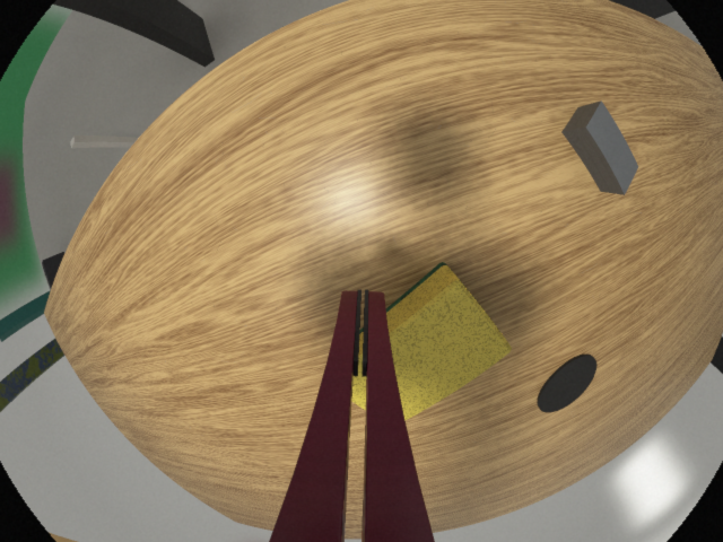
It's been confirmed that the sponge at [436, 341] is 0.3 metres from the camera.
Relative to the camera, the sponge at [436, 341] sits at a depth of 0.3 metres.
